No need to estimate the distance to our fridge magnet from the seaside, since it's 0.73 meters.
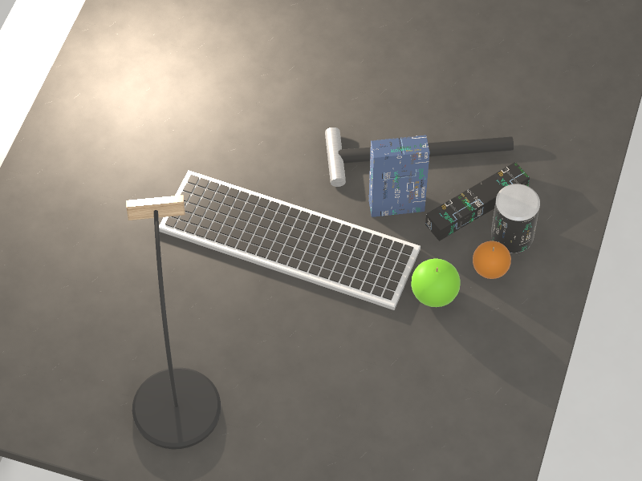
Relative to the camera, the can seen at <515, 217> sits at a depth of 2.81 meters.
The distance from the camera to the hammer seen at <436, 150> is 2.99 meters.
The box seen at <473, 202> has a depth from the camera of 2.91 meters.
